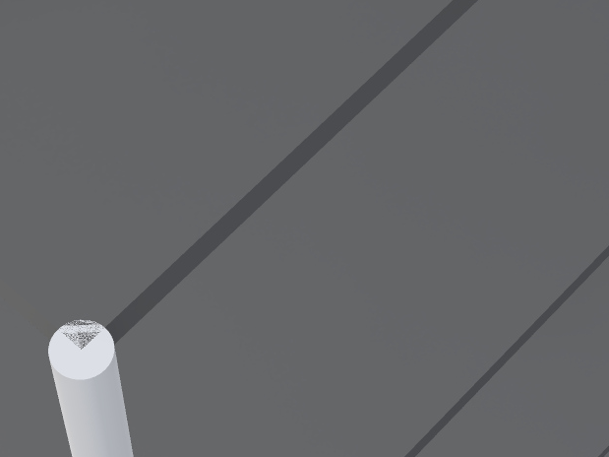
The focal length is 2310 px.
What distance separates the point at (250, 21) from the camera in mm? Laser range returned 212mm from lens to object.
212mm
